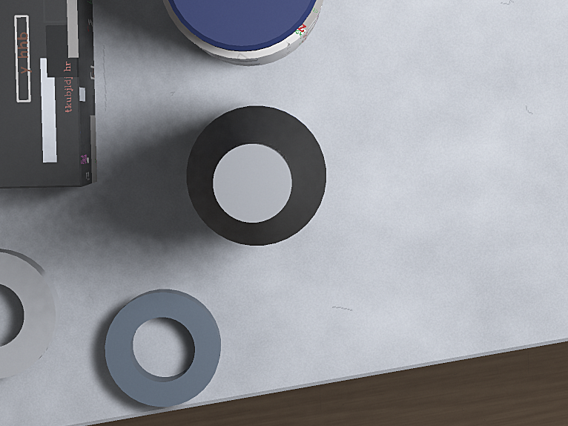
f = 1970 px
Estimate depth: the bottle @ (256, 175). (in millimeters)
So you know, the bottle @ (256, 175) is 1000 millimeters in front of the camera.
The answer is 1000 mm.
